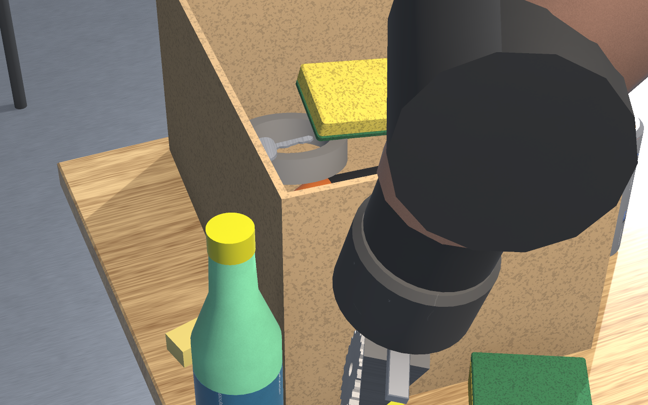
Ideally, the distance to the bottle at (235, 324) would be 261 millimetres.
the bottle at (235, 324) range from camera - 757 millimetres
